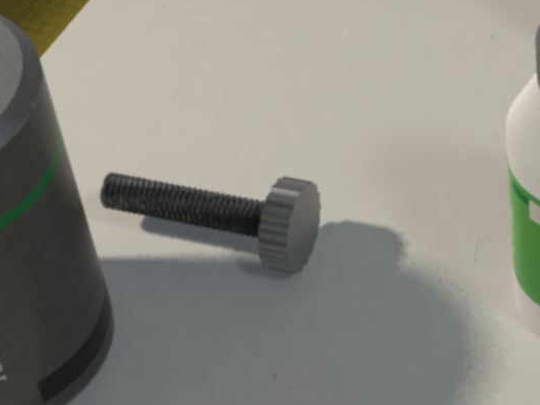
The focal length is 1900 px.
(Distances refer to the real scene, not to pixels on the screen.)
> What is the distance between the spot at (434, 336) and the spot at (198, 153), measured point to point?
11.4 centimeters.
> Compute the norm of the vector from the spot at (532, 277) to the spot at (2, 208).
15.2 centimeters.
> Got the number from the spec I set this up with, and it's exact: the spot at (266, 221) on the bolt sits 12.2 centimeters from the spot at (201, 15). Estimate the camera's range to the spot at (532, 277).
49.5 centimeters.
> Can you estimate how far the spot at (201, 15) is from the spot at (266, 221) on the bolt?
12.2 centimeters.
